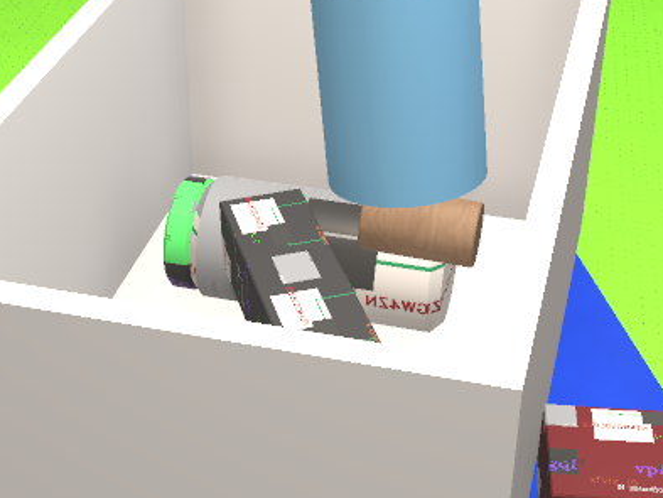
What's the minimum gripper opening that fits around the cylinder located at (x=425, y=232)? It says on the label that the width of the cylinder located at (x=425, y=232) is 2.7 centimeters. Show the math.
Physical span = 2.7 cm (as stated)
So the width is 2.7 cm.
